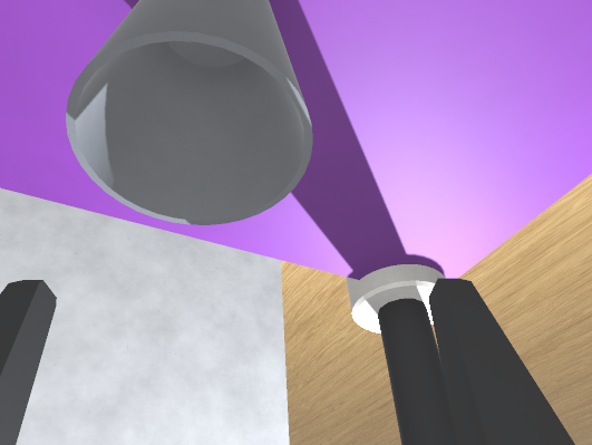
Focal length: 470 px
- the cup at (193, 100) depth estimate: 23 cm.
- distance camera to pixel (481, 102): 28 cm.
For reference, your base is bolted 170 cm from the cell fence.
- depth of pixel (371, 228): 37 cm.
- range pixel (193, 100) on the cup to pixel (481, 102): 17 cm.
